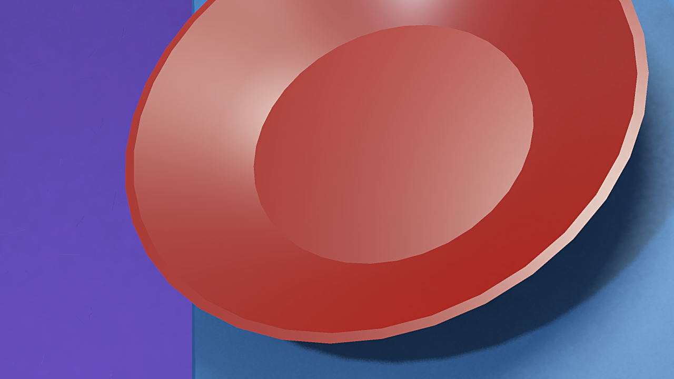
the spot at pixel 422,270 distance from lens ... 32 cm
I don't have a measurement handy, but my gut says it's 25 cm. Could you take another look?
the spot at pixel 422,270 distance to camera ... 32 cm
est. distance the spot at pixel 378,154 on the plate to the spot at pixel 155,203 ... 7 cm
